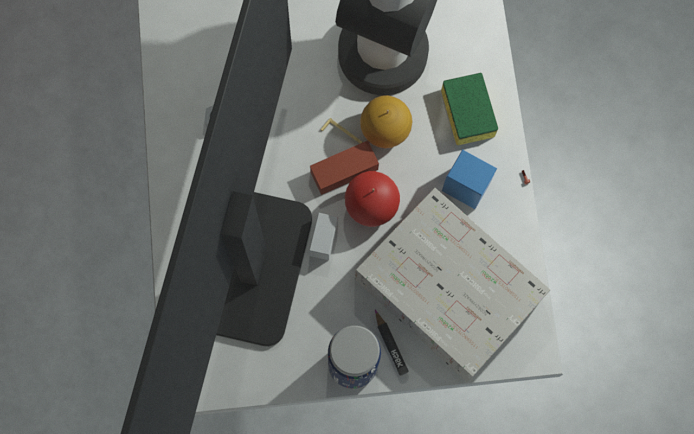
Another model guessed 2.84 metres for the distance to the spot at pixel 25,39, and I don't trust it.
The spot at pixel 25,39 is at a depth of 2.6 metres.
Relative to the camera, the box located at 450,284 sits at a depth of 1.46 metres.
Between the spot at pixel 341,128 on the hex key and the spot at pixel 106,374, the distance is 1.08 metres.
